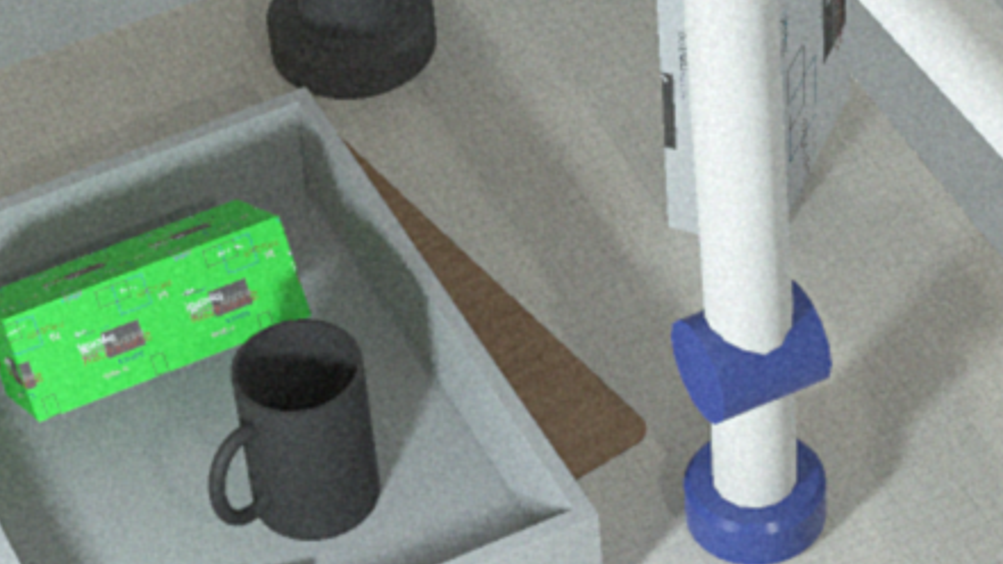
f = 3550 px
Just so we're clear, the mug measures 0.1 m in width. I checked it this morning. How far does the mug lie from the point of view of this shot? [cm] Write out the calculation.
True span ~ 10.0 cm, as given
Edges: (233, 429), (371, 429)
Span in pixels = 371 - 233 = 138 px
Distance = focal length * true span / span in pixels = 3550 * 10.0 / 138 = 257.2 cm
